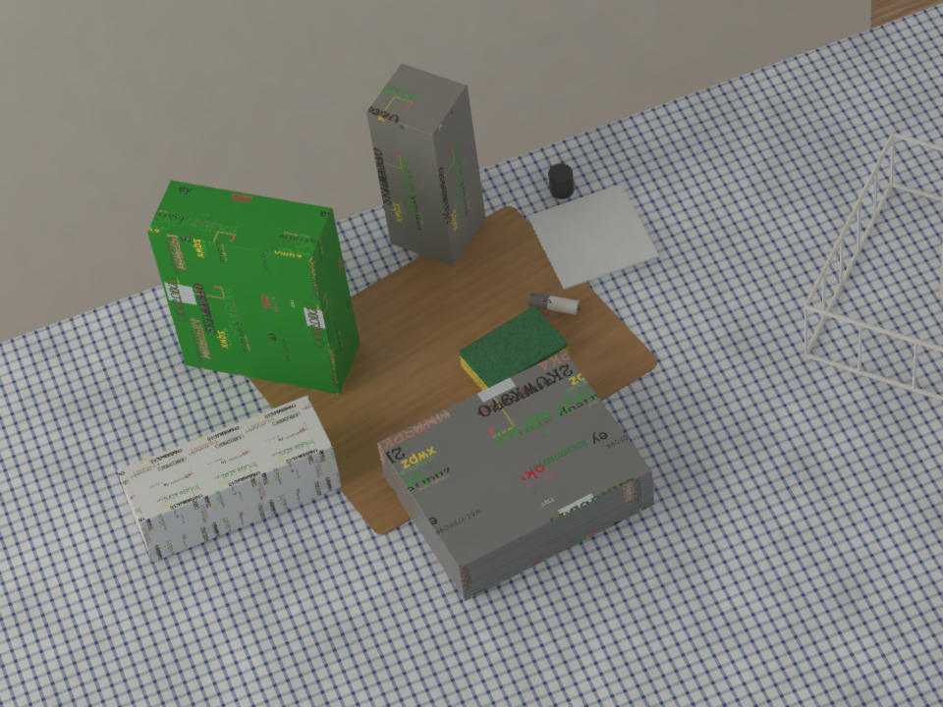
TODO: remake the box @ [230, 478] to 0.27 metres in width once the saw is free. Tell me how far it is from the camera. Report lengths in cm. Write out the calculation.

True span ≈ 9.2 cm
Edge pixels: (213, 432), (249, 523)
Span in pixels = √((249 − 213)² + (523 − 432)²) = 98 px
Focal length ≈ 2910 px
Depth = focal length × true span ÷ span in pixels = 2910 × 9.2 ÷ 98 = 273.2 cm
